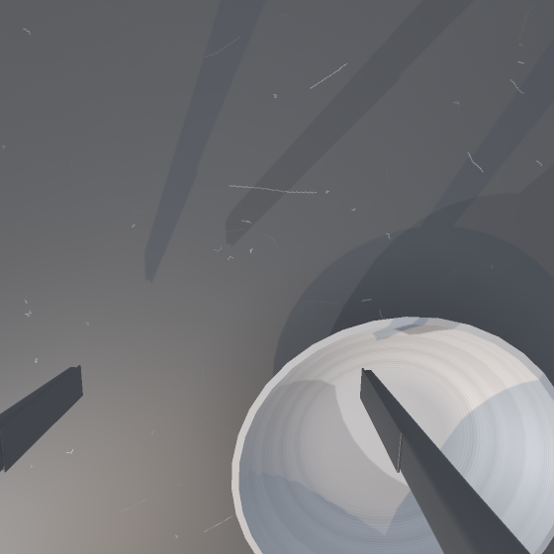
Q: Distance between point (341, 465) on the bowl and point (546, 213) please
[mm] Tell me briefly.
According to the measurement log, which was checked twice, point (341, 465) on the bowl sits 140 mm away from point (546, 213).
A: 140 mm
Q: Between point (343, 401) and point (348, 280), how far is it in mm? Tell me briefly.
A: 54 mm
